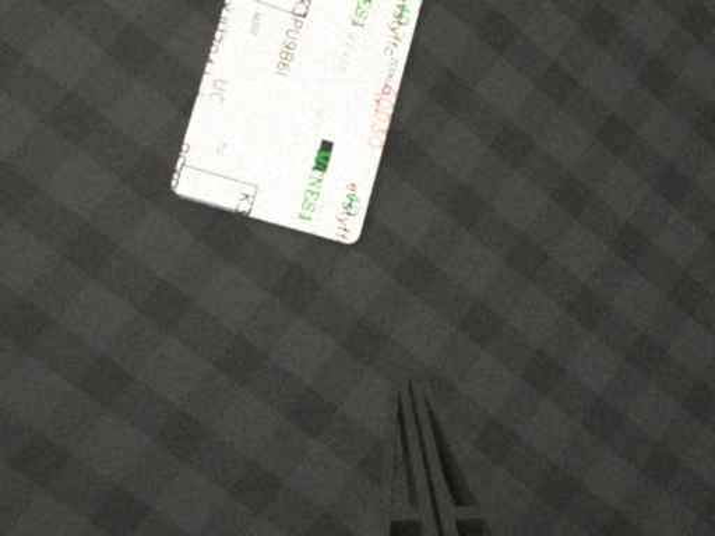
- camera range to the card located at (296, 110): 4.8 inches
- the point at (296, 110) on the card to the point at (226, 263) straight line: 1.9 inches
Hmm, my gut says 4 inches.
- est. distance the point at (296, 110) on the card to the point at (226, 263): 1.9 inches
